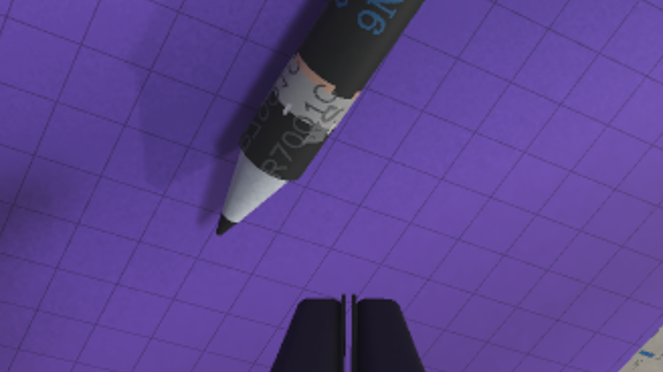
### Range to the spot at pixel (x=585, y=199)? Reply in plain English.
The depth is 27.2 centimeters.

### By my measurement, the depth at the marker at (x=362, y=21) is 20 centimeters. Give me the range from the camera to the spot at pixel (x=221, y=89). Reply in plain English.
The depth is 22.6 centimeters.

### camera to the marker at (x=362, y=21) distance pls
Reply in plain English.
The depth is 20 centimeters.

